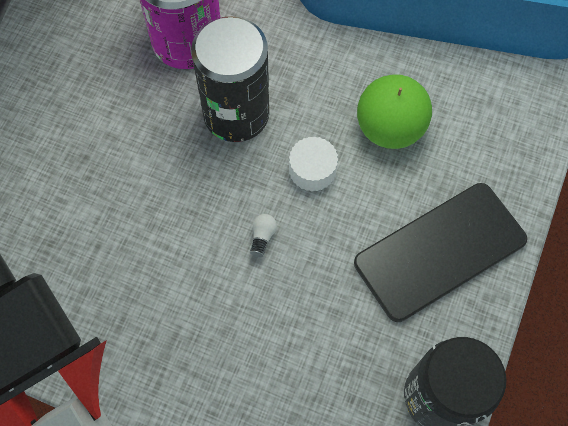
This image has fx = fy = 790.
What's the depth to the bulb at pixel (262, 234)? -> 0.725 metres.
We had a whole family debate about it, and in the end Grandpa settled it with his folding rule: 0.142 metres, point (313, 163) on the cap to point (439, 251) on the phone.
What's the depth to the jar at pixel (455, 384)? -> 0.595 metres.
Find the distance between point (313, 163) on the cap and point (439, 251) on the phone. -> It comes to 0.142 metres.
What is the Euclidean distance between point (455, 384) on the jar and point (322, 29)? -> 0.406 metres
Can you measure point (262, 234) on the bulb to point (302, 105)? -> 0.151 metres
